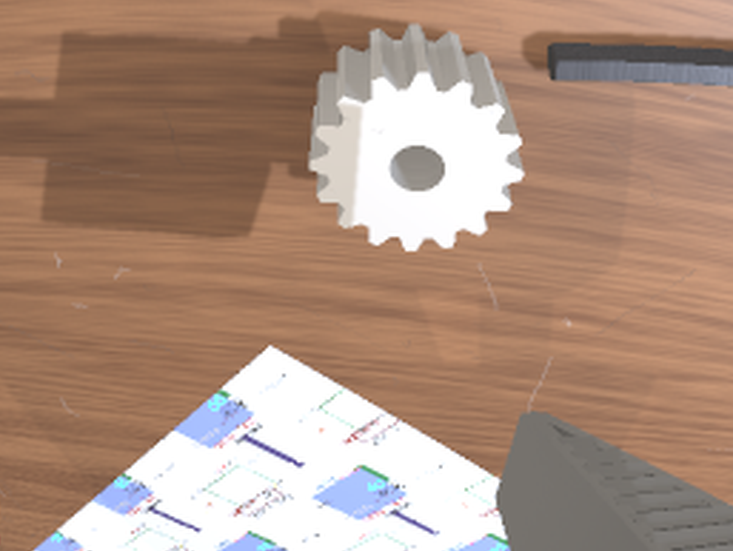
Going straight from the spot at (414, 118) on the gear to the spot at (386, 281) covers 5.1 centimeters.
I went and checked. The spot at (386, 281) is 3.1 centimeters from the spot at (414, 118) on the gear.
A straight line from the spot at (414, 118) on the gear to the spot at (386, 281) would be 3.1 centimeters long.
